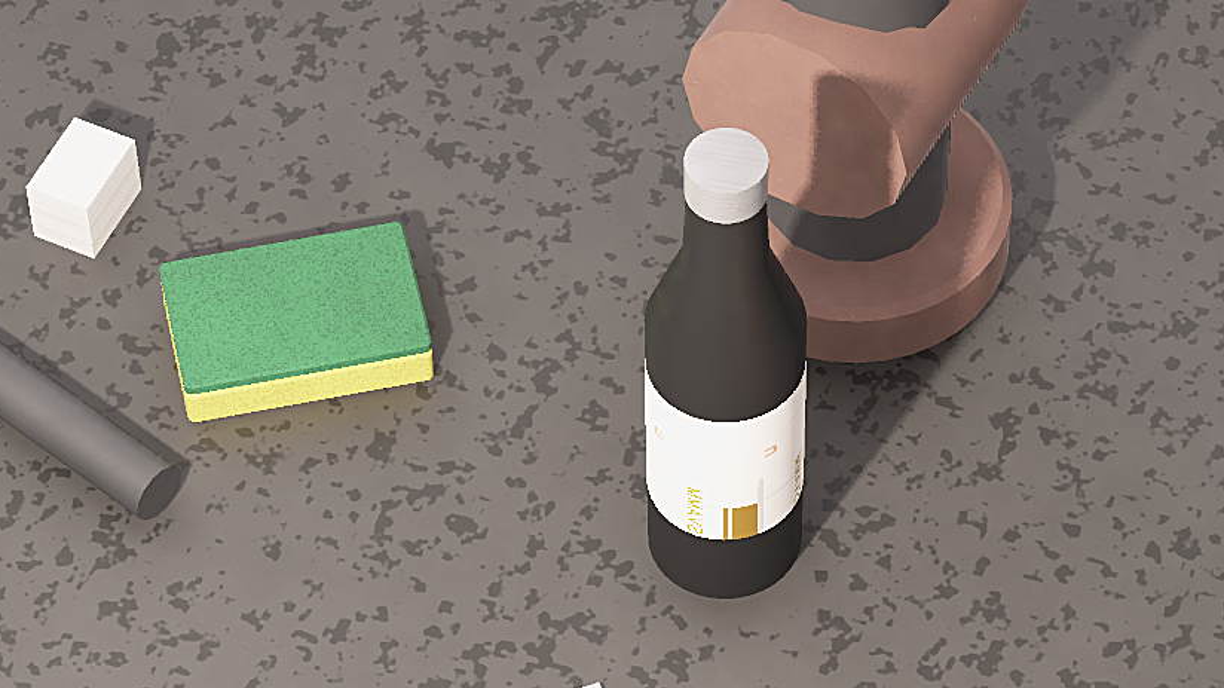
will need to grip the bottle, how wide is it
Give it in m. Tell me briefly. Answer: The physical width of the bottle comes out to 0.06 meters.
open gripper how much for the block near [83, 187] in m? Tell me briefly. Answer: The physical width of the block near [83, 187] comes out to 0.04 meters.
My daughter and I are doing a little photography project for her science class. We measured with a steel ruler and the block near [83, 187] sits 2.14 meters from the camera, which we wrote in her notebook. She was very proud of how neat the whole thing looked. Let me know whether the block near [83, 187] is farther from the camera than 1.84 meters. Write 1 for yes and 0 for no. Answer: 1
